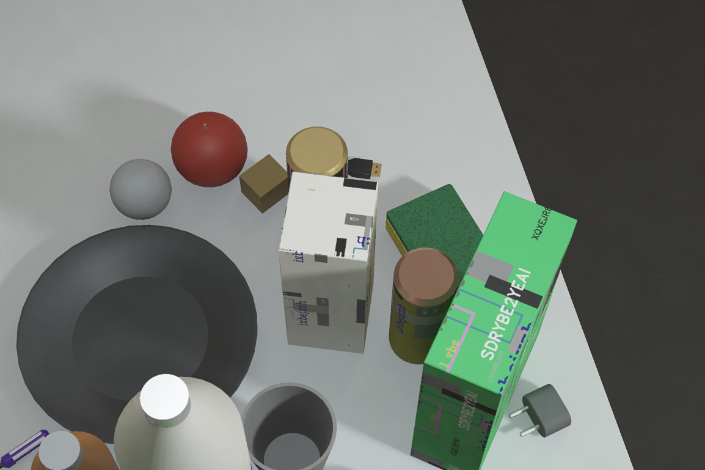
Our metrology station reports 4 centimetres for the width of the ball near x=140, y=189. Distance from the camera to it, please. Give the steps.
True size = 4.0 cm (from the question)
Endpoints: (109, 189), (171, 189)
Apparent size = 171 - 109 = 62 px
Focal length ≈ 1280 px
Distance = focal length * true size / apparent size = 1280 * 4.0 / 62 = 82.6 cm
